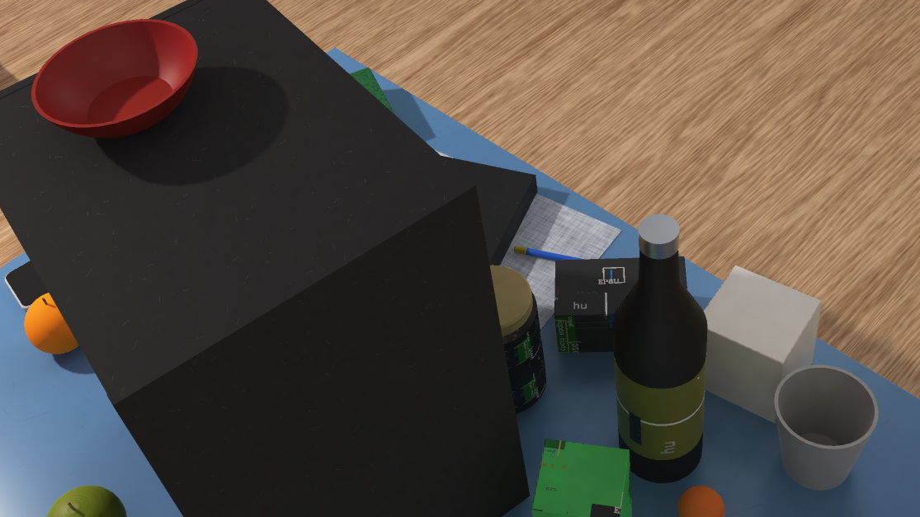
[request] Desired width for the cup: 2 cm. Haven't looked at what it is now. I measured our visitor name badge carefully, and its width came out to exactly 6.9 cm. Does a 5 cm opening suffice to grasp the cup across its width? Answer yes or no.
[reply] no
